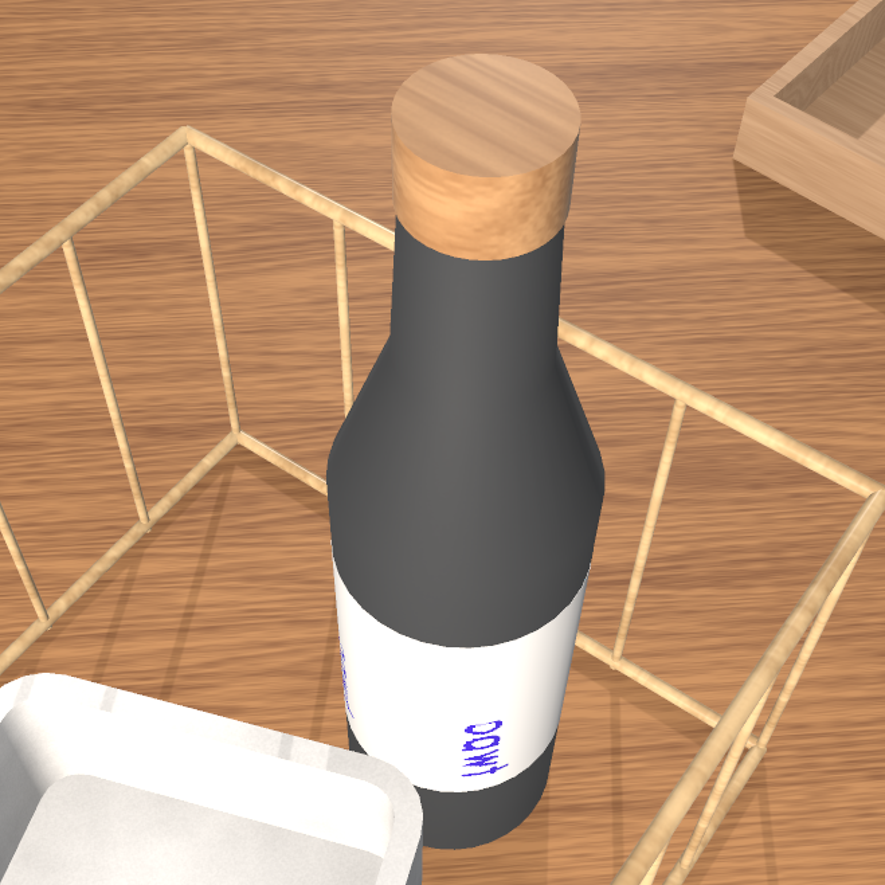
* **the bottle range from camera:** 25.8 cm.
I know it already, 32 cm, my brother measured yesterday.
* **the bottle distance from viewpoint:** 32 cm.
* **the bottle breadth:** 6.9 cm.
